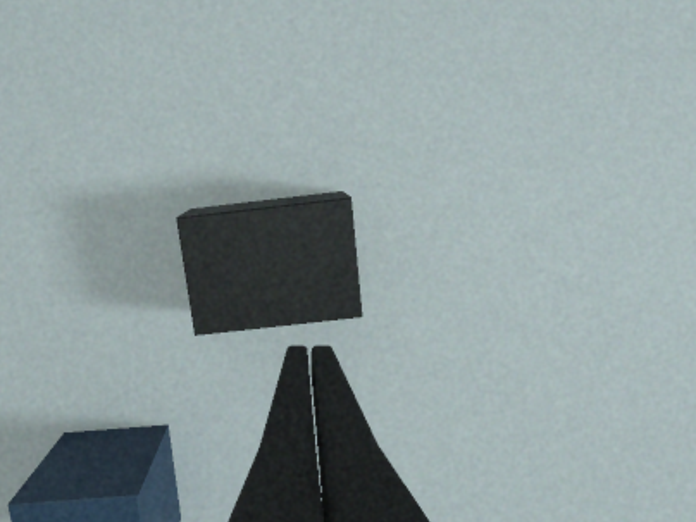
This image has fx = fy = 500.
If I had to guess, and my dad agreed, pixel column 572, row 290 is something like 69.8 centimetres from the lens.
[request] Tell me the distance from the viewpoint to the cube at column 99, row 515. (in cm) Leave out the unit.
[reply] 18.3
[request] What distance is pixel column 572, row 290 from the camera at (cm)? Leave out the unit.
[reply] 24.1
